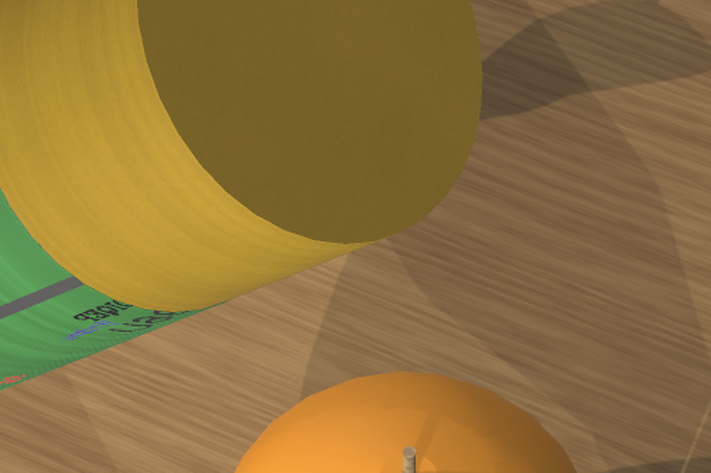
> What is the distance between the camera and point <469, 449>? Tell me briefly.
Point <469, 449> sits 36.9 inches from the camera.
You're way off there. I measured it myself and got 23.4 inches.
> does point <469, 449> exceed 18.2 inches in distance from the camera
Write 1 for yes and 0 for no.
1
